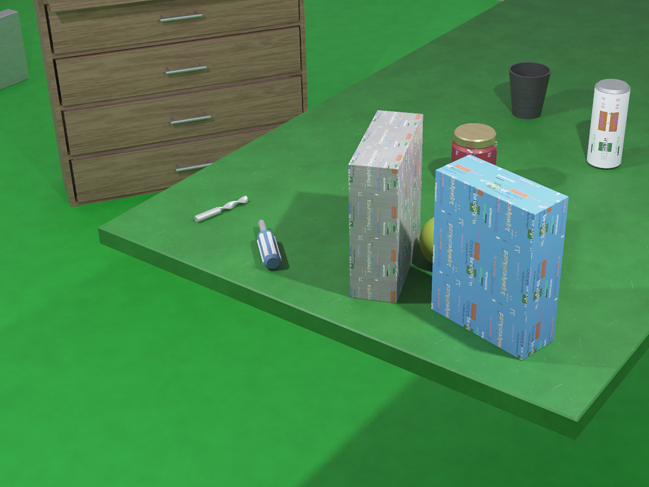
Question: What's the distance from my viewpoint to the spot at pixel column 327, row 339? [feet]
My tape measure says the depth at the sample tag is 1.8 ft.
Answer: 8.4

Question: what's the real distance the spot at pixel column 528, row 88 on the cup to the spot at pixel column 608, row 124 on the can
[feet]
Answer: 0.7

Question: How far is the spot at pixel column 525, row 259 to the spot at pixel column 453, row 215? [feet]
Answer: 0.4

